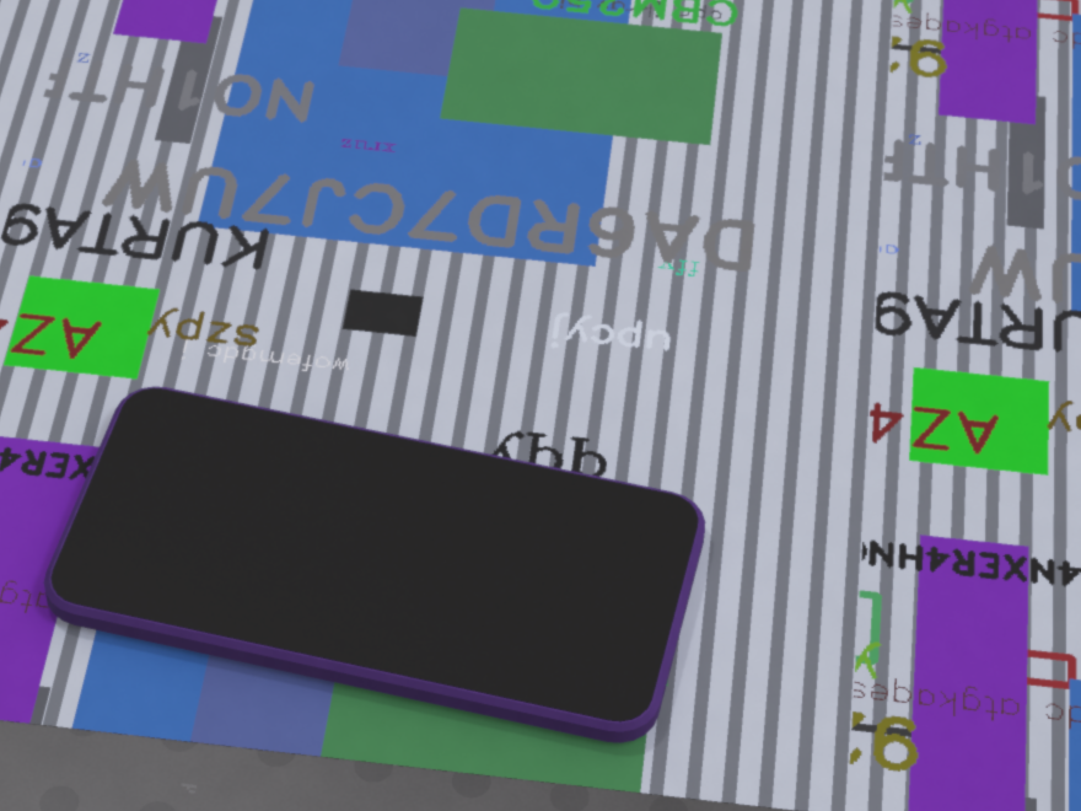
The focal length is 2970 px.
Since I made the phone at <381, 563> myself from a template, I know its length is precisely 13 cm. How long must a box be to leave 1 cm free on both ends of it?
15 cm
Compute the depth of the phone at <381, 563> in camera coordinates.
~61.8 cm
